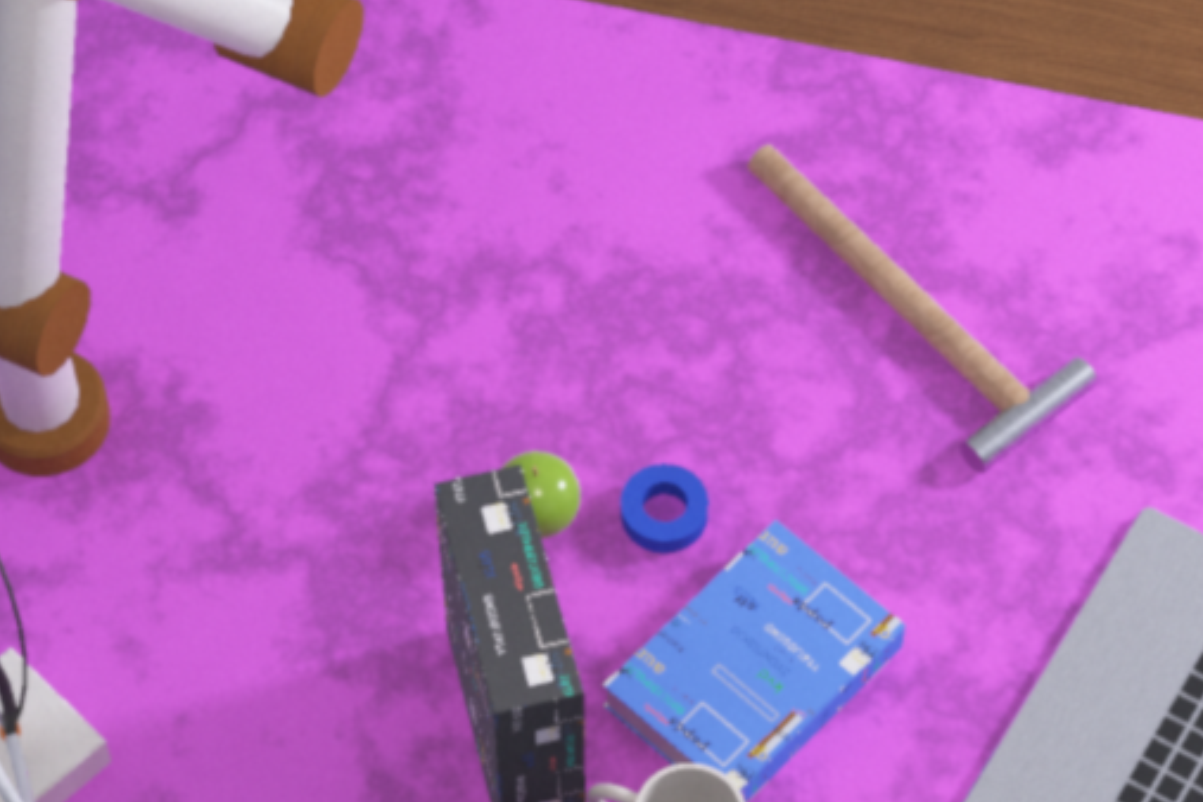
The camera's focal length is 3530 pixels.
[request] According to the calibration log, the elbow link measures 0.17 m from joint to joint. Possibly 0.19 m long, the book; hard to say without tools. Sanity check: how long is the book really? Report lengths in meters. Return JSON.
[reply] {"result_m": 0.18}
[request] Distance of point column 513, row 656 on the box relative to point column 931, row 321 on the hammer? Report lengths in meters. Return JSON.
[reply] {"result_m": 0.5}
